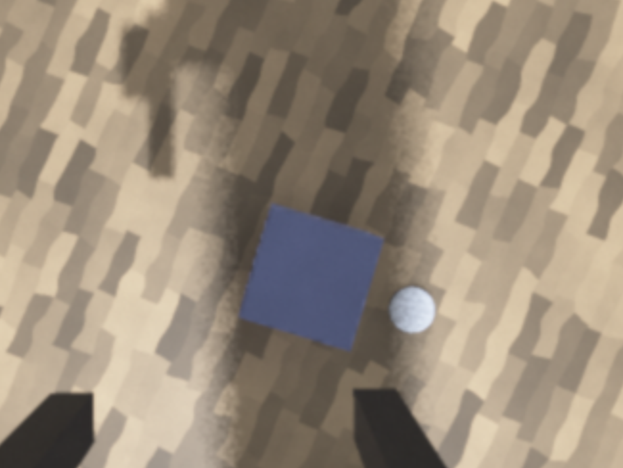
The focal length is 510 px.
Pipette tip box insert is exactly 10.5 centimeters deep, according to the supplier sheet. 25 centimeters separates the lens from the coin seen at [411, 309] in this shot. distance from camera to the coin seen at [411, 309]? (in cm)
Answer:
It's 25 centimeters, as stated.
